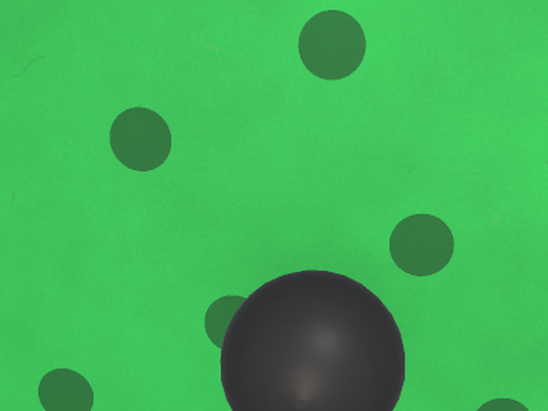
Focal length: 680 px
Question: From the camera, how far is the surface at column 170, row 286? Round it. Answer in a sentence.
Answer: Seen from the camera, the surface at column 170, row 286 lies at a depth of 18 centimeters.

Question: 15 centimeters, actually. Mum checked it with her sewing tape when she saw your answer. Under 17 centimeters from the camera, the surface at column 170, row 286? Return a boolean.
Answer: true

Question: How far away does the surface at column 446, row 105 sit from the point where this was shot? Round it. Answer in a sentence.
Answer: The z-distance from the camera to the surface at column 446, row 105 is 13 centimeters.

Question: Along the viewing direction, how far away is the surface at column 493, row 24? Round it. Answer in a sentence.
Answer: The camera sees the surface at column 493, row 24 at a depth of 13 centimeters.

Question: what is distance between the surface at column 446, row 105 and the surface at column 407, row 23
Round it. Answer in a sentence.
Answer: A string stretched from the surface at column 446, row 105 to the surface at column 407, row 23 would measure 2 centimeters.

